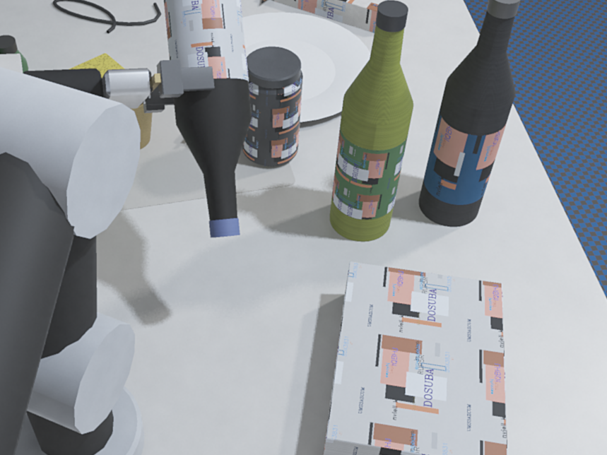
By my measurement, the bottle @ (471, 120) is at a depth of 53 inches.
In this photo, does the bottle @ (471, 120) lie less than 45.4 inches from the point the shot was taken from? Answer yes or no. No
